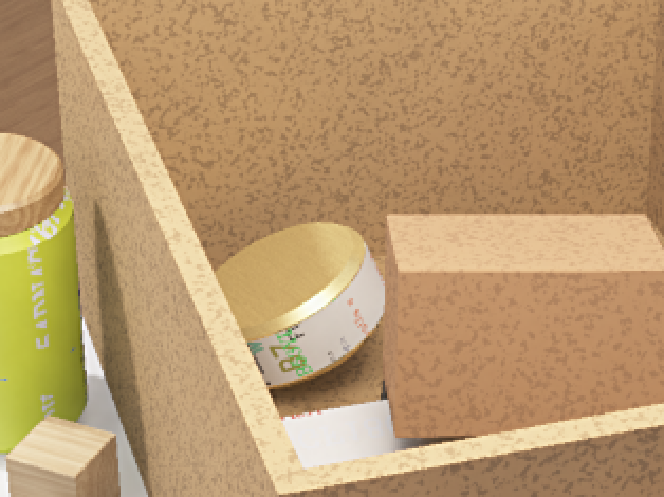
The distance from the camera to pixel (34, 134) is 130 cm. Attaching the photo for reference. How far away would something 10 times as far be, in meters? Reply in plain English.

Going by the figure you gave, it's 13m.

